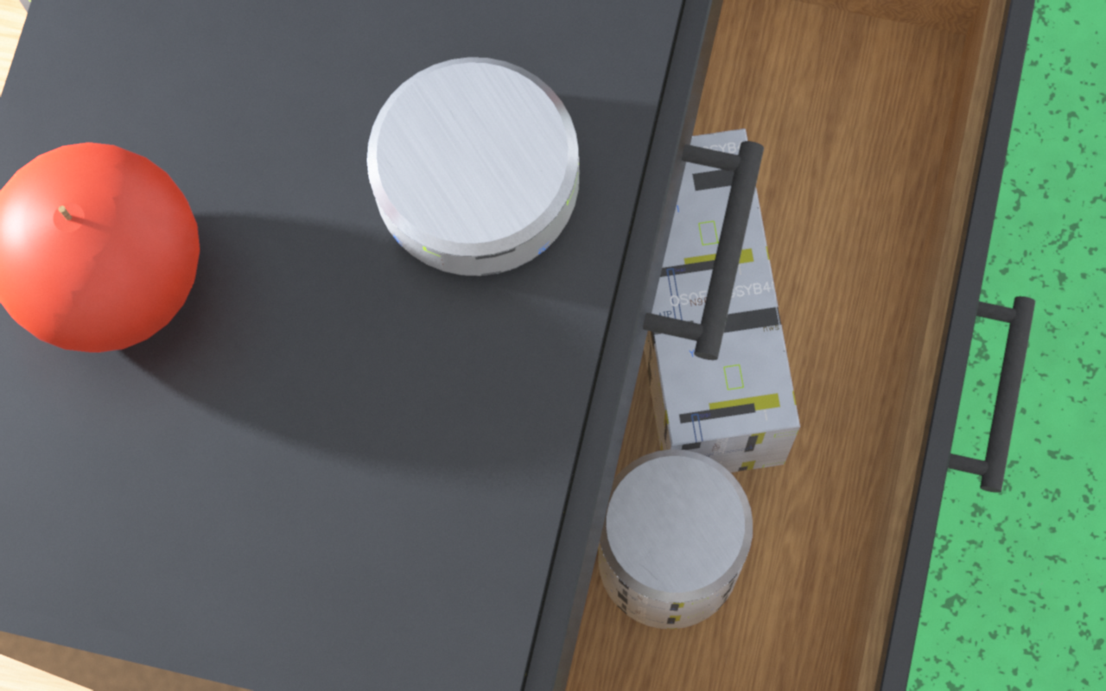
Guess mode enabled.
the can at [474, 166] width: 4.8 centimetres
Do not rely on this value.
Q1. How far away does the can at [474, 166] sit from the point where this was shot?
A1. Roughly 81.2 centimetres.

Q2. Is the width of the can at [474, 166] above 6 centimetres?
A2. Yes.

